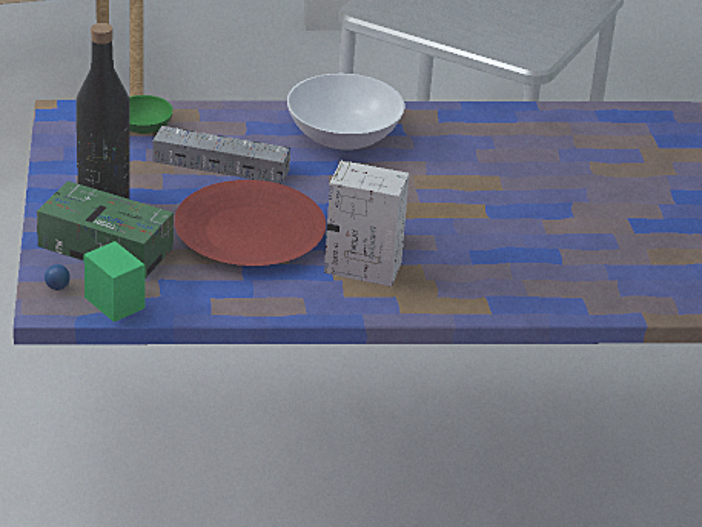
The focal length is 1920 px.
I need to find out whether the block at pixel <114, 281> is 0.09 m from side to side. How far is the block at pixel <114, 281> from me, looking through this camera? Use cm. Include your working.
Physical size ≈ 8.2 cm
Endpoints: (85, 281), (143, 281)
Size in the image = 143 - 85 = 58 px
Distance = focal length × physical size / size in the image = 1920 × 8.2 / 58 = 271.4 cm
